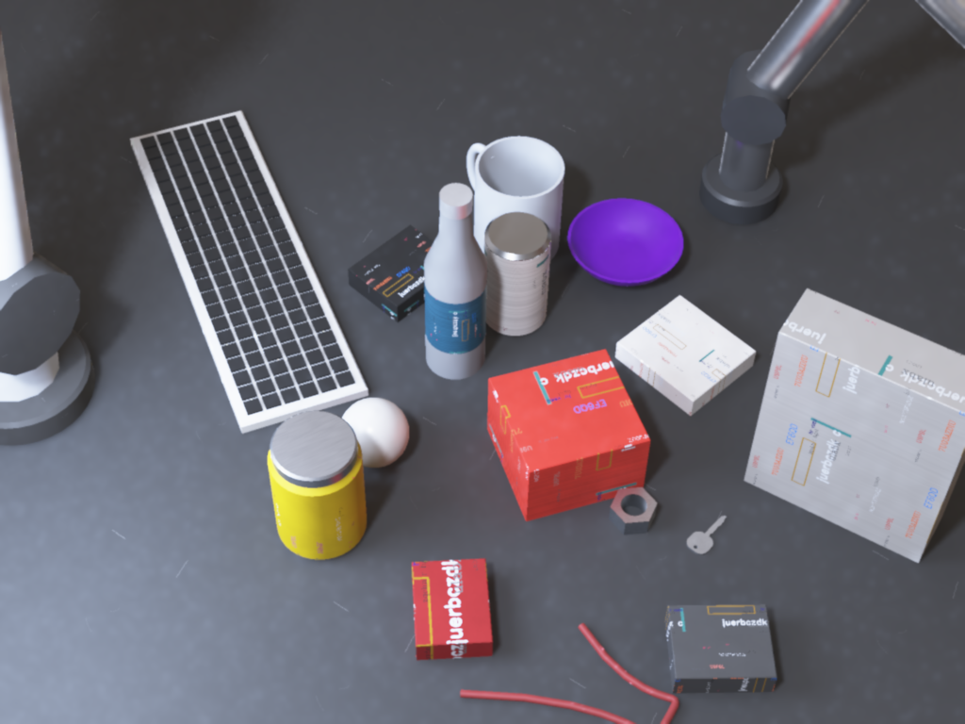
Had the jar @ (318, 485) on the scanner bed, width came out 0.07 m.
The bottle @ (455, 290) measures 0.05 m across.
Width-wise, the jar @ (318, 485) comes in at 0.07 m.
